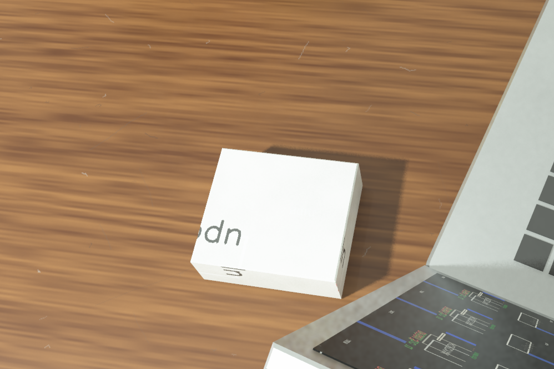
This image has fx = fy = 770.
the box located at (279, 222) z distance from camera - 16.1 in
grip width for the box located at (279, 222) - 3.2 in
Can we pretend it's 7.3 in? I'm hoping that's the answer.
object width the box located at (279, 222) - 3.2 in
